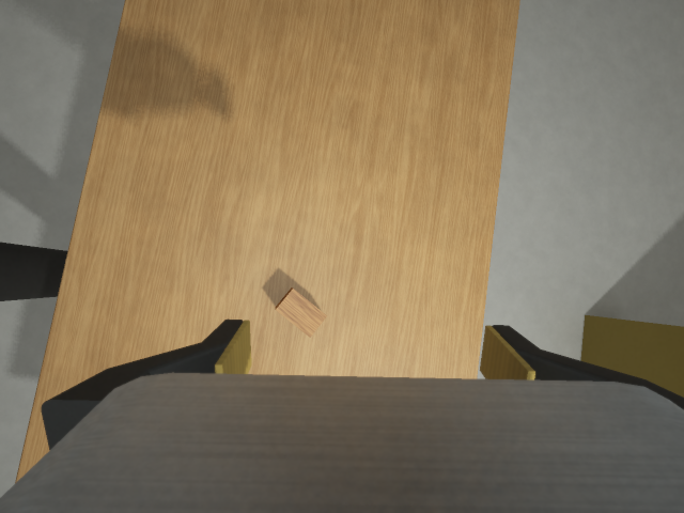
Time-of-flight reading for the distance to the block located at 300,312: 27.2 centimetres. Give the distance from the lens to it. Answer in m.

0.272 m

